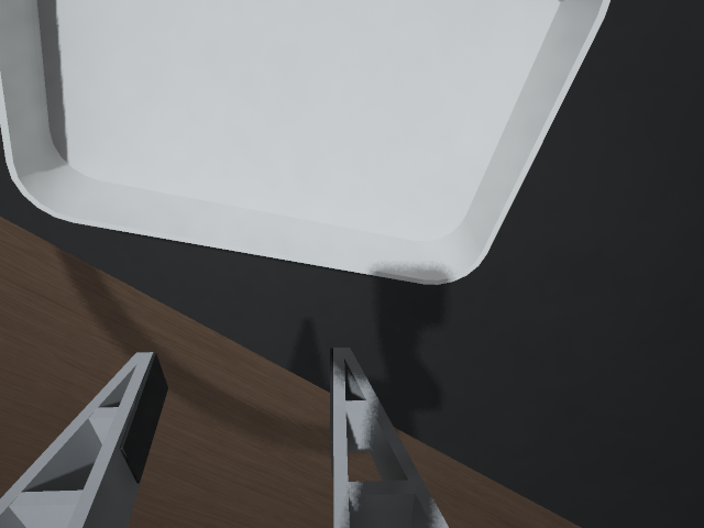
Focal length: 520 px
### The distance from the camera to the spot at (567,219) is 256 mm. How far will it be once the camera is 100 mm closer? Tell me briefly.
That comes to 156 mm.

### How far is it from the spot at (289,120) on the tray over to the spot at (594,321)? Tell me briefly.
208 mm

